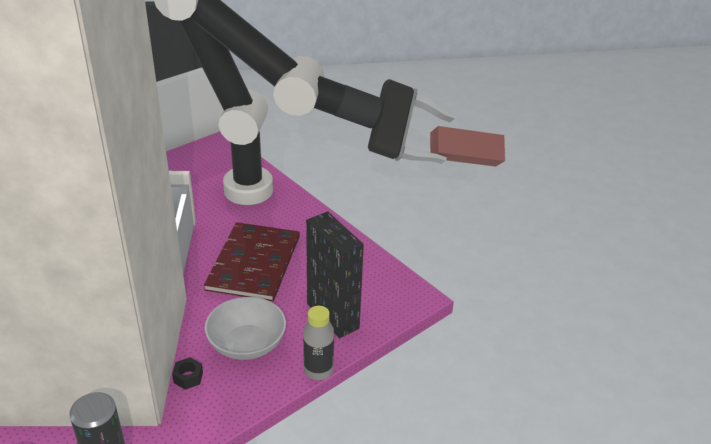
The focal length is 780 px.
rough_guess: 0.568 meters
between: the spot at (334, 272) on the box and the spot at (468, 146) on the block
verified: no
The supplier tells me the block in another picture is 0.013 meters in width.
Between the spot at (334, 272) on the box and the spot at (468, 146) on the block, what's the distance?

I get 0.379 meters.

